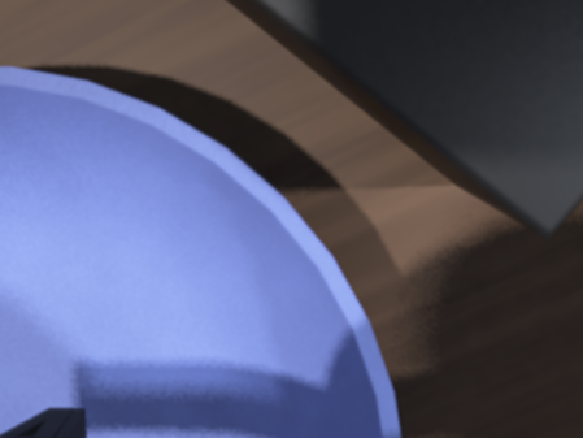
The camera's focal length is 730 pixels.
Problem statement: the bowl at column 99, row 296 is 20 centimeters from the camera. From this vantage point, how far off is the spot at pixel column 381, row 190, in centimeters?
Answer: 19.8 centimeters
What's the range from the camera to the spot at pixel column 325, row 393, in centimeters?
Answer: 18.4 centimeters
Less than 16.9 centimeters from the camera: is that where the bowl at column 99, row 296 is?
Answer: No
